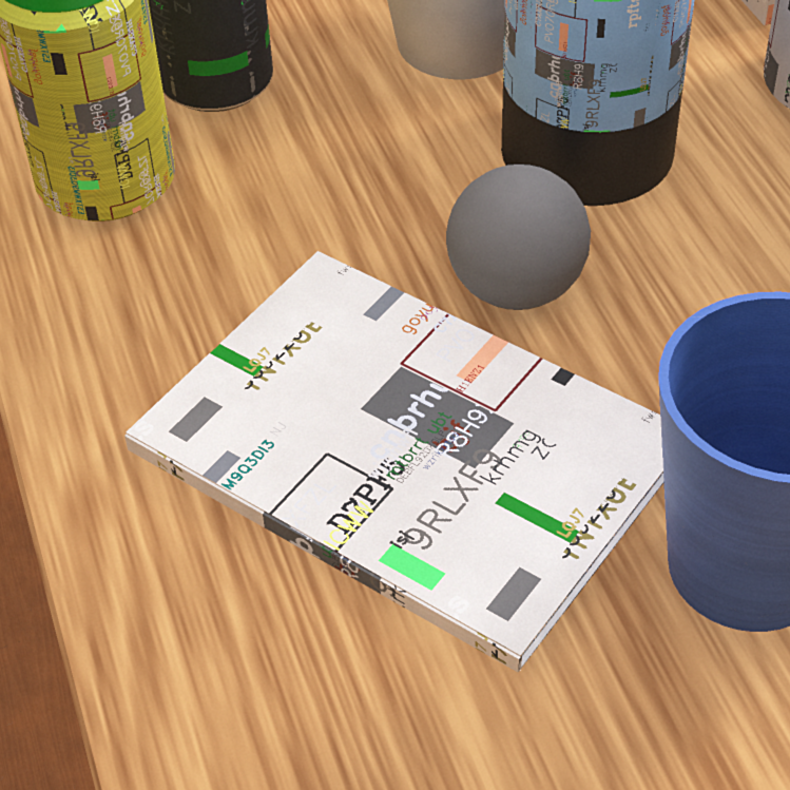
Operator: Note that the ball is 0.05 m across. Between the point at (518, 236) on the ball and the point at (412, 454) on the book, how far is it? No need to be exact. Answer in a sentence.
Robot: The vector from the point at (412, 454) on the book to the point at (518, 236) on the ball has a length of 0.08 m.
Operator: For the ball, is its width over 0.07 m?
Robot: Nope.
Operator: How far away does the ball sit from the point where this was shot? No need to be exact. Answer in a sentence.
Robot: Along the camera's viewing axis, the ball is 0.57 m out.
